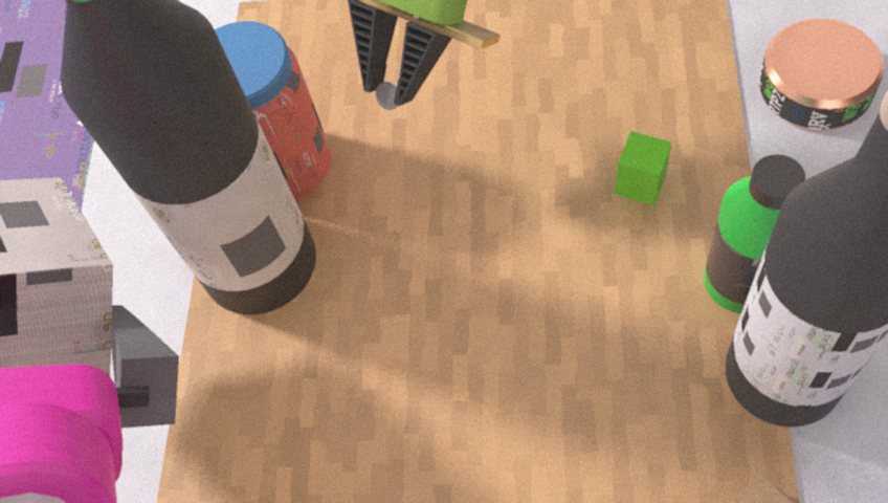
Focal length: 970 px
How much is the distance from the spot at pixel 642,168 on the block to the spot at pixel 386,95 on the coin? 18.5 centimetres
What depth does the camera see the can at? 71.5 centimetres
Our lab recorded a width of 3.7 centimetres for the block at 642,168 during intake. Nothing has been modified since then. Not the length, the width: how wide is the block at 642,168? 3.7 centimetres
